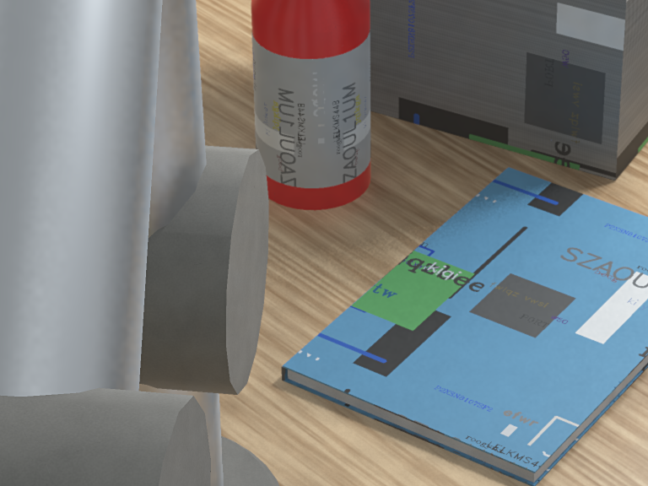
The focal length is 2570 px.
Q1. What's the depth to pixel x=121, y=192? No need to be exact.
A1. 32 inches

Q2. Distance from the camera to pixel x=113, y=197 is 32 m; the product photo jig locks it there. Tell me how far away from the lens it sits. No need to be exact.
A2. About 32 inches, going by the photo. Is 32 m a typo?

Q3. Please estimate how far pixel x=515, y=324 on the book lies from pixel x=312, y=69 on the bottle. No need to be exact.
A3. 7 inches

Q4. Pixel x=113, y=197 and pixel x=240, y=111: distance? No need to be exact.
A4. 28 inches

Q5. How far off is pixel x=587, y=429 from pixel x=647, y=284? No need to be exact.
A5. 5 inches

